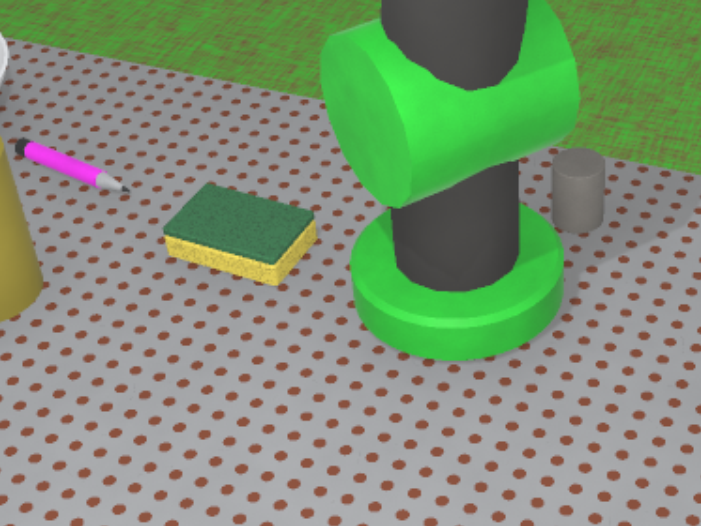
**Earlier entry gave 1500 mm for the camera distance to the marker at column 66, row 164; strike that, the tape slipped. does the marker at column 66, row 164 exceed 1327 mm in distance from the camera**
no

